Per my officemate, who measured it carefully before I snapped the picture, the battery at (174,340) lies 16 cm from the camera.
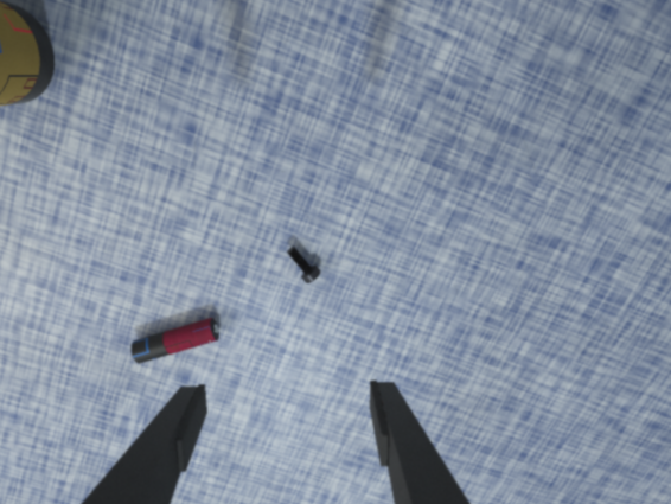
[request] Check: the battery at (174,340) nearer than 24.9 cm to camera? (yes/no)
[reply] Yes.
